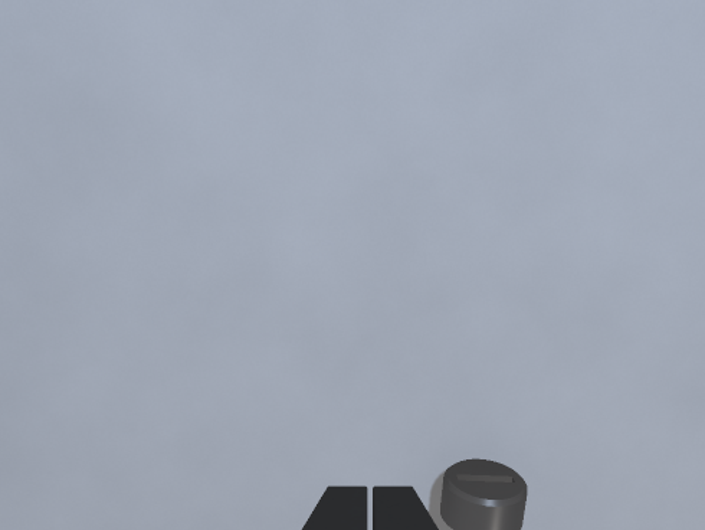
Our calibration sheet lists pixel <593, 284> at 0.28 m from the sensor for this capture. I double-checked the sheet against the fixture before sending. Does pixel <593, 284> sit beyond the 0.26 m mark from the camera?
yep
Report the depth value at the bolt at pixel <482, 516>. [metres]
0.27 m
